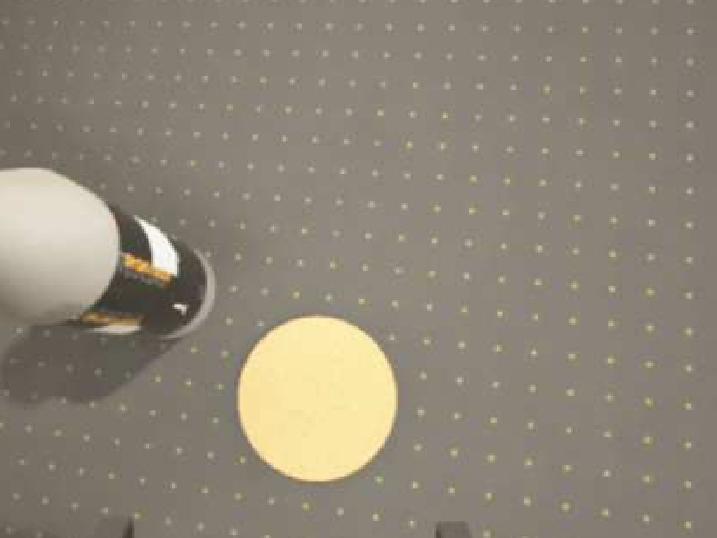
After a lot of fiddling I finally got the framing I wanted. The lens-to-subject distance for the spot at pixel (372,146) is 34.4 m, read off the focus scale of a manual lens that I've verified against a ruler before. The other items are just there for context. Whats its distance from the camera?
Roughly 34.4cm. The 34.4 m figure must have the wrong number or unit.
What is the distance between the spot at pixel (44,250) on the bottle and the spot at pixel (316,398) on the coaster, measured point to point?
17.6cm.
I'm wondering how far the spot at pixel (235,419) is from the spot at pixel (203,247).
10.9cm.
